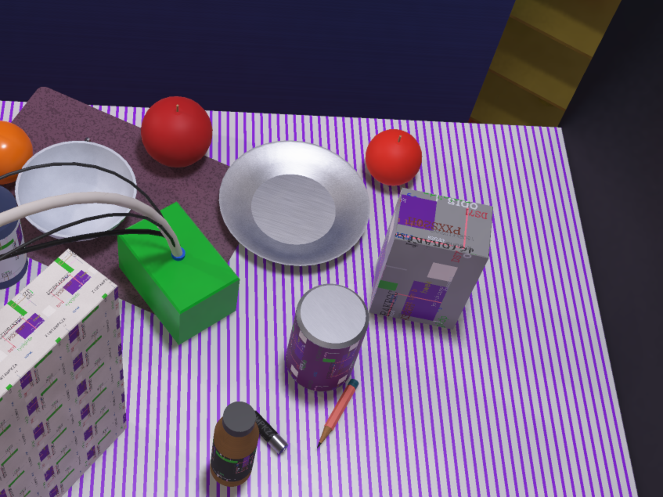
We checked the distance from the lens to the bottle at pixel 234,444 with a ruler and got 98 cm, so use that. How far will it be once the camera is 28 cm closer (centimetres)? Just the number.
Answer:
70
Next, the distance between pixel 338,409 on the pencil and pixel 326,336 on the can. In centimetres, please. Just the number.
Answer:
10.8
